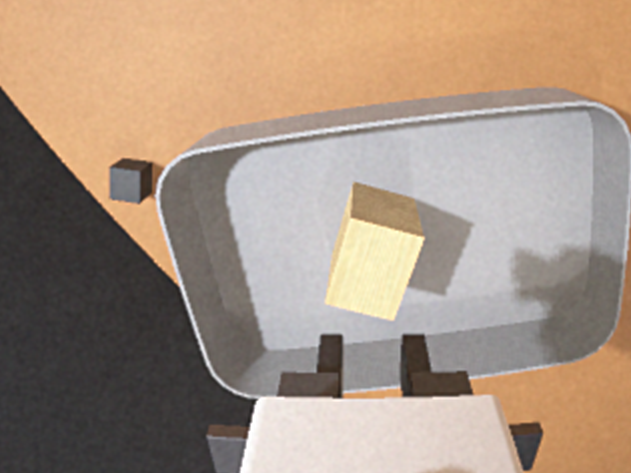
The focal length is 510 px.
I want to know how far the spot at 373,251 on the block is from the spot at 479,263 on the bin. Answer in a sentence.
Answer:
It's about 118 millimetres.
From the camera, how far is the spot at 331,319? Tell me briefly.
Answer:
Around 411 millimetres.
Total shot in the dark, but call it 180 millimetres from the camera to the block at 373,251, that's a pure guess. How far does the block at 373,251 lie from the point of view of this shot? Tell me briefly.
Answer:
Roughly 305 millimetres.
